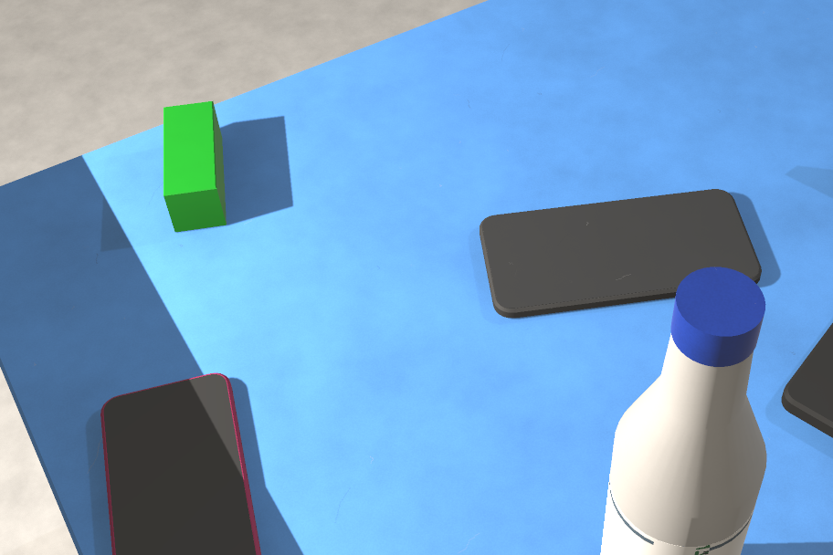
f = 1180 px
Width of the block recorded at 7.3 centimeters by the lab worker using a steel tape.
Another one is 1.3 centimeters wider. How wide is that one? 8.6 centimeters
